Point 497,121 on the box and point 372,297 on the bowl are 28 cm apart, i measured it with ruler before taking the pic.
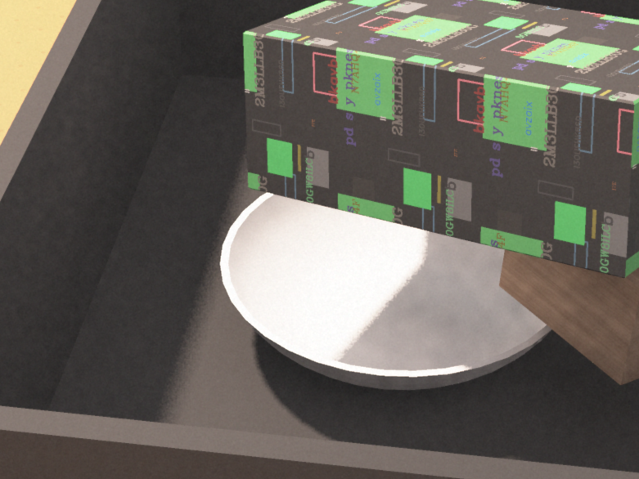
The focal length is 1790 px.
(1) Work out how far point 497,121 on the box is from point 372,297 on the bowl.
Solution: 28 cm, as you mentioned.
